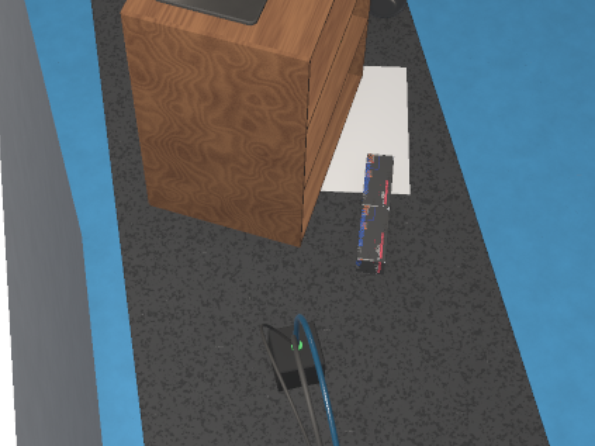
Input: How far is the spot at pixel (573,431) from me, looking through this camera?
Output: 272 centimetres.
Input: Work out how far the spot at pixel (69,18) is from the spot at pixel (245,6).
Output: 189 centimetres.
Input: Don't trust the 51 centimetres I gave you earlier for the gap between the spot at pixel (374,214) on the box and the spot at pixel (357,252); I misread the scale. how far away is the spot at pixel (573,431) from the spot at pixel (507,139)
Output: 83 centimetres.
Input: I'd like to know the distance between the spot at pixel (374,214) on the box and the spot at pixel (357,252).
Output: 8 centimetres.
